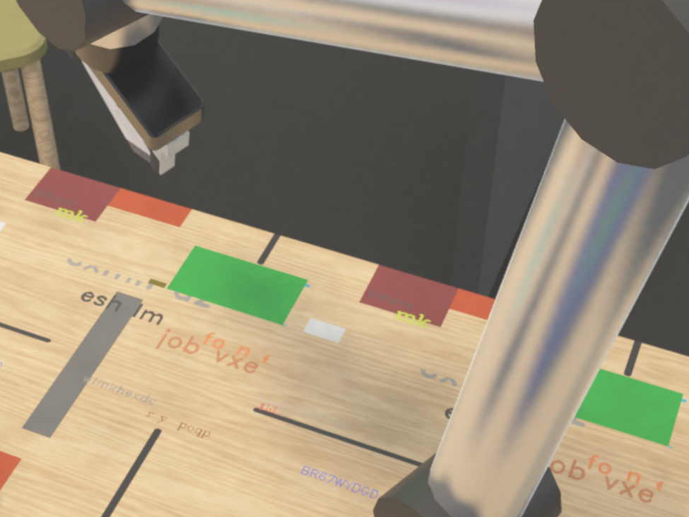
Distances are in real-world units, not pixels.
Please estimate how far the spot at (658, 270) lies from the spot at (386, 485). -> Estimated: 1264 mm.
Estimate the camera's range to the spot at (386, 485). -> It's roughly 1074 mm from the lens.
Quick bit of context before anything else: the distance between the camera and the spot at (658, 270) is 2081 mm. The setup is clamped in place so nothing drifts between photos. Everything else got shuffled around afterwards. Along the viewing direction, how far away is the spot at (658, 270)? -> 2081 mm.
